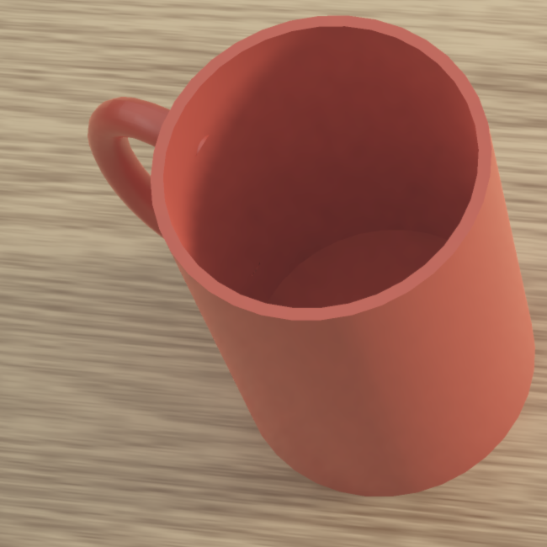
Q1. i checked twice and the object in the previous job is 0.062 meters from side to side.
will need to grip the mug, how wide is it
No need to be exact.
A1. 0.08 meters

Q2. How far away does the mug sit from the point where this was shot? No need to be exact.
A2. 0.68 meters

